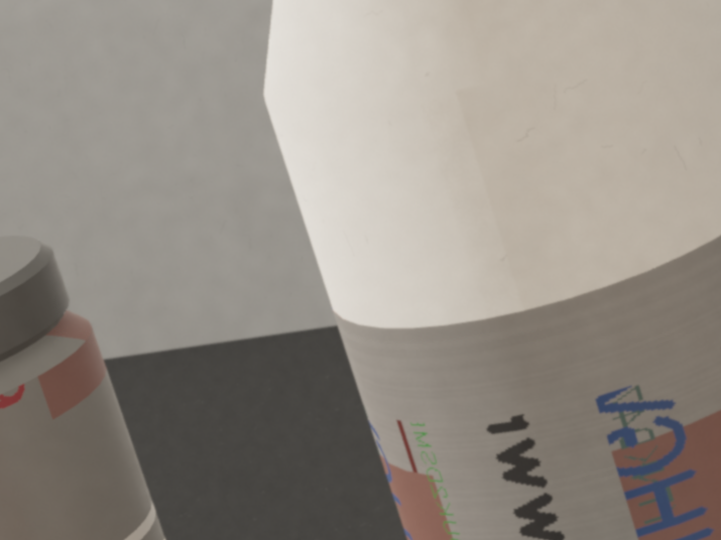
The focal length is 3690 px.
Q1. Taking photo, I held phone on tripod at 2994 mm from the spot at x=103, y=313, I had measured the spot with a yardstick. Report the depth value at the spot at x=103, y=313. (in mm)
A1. The distance between the lens and the spot at x=103, y=313 is 2994 mm.

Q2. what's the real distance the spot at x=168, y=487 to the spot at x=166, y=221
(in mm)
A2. The 3D distance between the spot at x=168, y=487 and the spot at x=166, y=221 comes to 356 mm.

